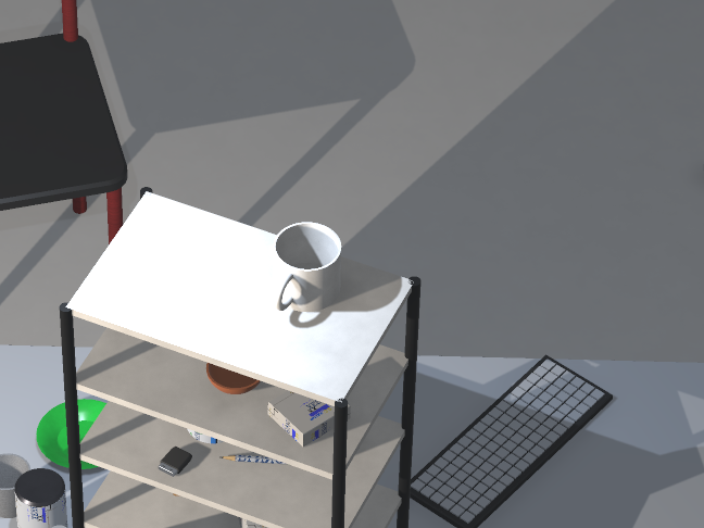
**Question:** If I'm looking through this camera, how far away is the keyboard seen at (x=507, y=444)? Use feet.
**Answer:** 17 ft from the camera.

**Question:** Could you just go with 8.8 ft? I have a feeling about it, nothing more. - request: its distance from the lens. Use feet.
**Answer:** The camera is 17 ft from the keyboard seen at (x=507, y=444).

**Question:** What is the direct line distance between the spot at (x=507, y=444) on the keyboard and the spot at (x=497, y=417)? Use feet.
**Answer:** approx 0.2 ft

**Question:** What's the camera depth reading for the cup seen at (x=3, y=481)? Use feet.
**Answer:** That's 16.8 ft.

